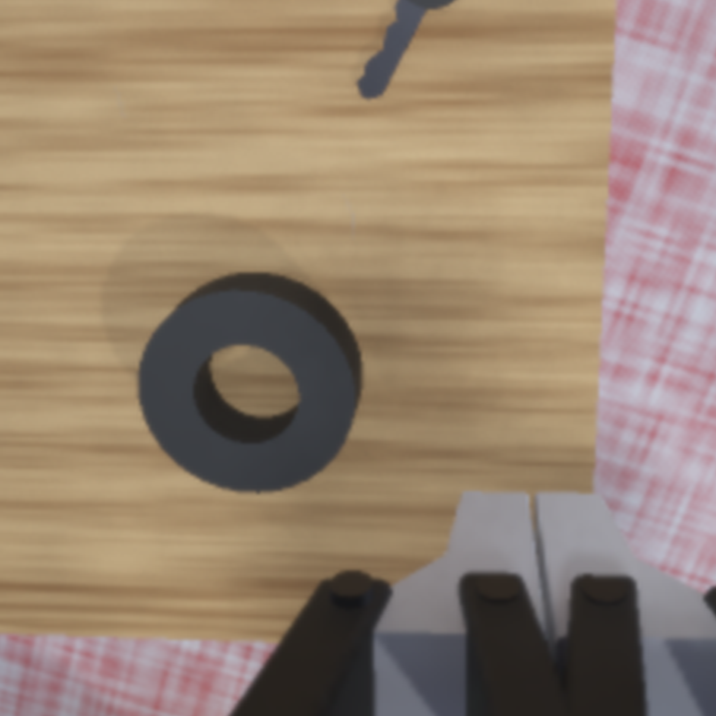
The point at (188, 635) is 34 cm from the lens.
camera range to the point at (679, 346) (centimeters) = 28
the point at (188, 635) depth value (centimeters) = 34
